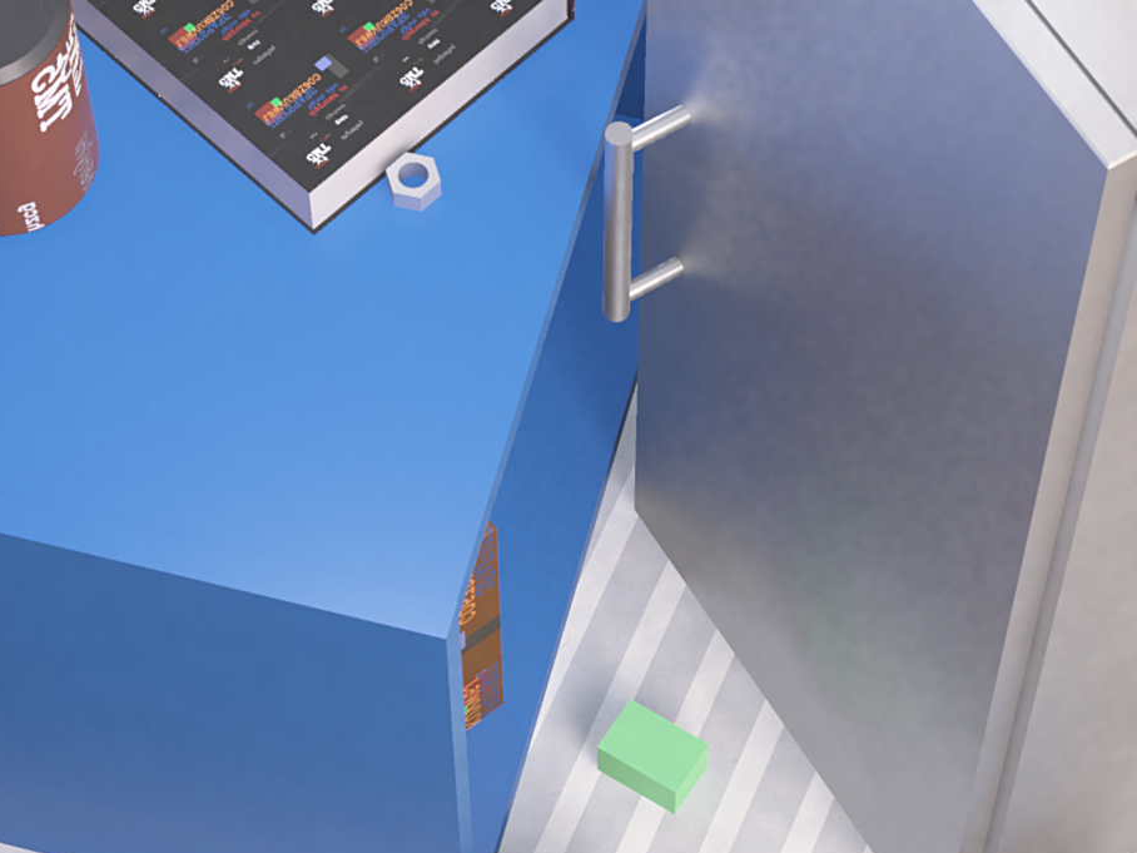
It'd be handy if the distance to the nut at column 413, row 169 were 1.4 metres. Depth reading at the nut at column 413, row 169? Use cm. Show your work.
Actual span ≈ 2.0 cm
Endpoints: (390, 189), (438, 173)
Apparent span = √((438 − 390)² + (189 − 173)²) = 51 px
Focal length ≈ 3910 px
Depth = focal length × actual span / apparent span = 3910 × 2.0 / 51 = 153.3 cm
